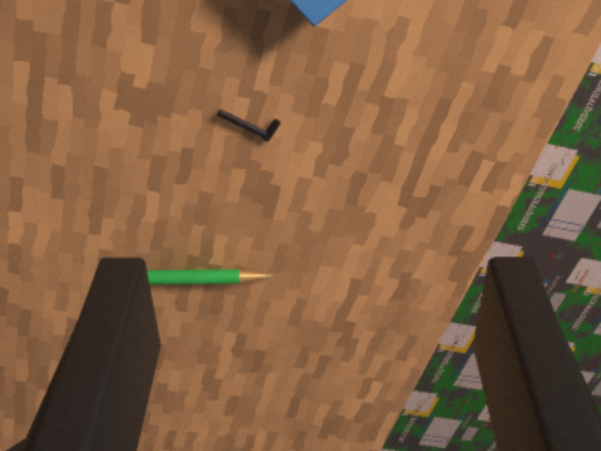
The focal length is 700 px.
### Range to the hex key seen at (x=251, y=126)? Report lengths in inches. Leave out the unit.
15.6

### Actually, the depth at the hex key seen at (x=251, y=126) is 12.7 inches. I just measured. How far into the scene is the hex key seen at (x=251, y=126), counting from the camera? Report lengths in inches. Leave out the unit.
12.7

